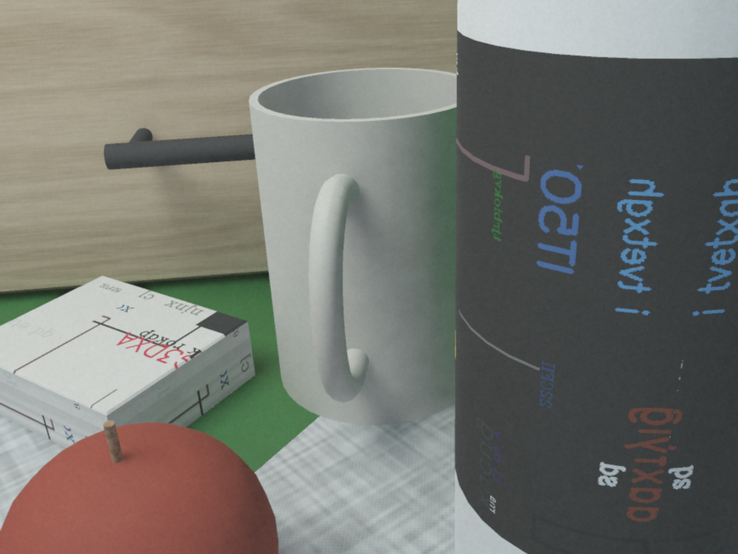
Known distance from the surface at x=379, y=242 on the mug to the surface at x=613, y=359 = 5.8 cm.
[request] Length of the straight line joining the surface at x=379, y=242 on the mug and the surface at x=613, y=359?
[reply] 5.8 cm
